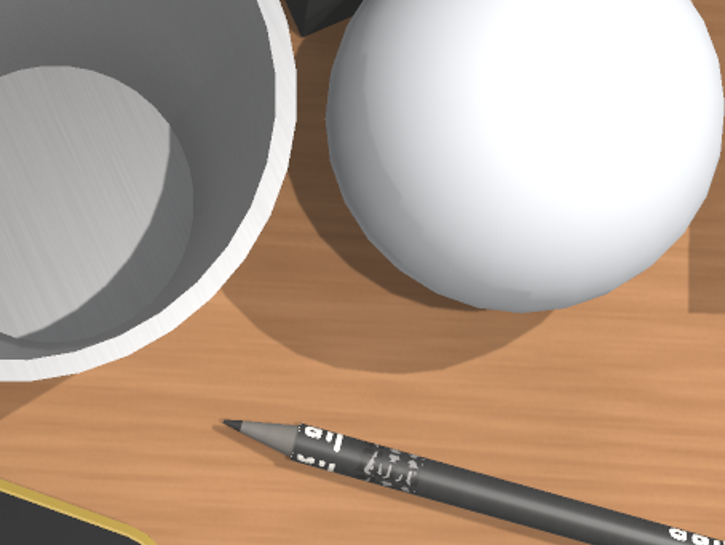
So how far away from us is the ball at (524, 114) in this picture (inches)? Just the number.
13
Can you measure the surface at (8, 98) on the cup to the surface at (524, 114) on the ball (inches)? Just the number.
4.2
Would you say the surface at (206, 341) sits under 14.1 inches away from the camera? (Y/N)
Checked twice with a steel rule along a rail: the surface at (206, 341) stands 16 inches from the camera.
N
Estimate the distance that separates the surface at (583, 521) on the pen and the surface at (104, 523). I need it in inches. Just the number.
3.5
